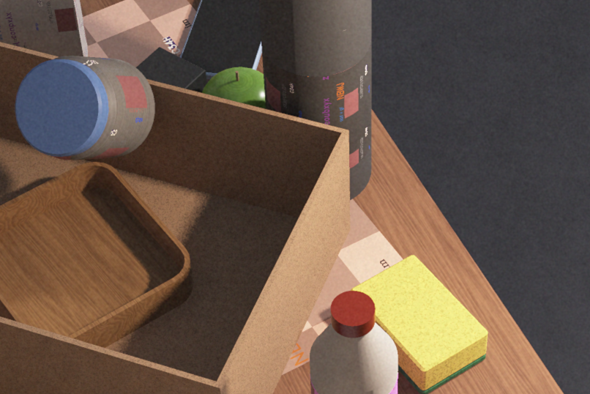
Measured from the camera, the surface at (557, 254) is 240.2 cm away.
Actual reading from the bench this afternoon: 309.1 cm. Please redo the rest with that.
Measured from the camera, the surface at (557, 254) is 309.1 cm away.
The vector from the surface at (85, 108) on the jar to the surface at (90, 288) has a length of 22.1 cm.
